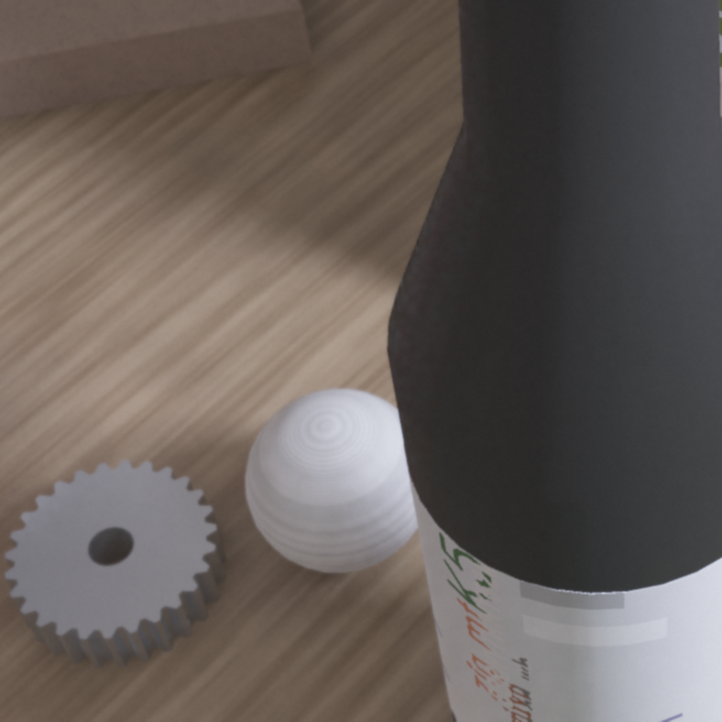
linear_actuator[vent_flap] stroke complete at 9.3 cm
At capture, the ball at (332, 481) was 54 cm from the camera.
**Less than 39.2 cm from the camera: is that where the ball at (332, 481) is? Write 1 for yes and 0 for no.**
0

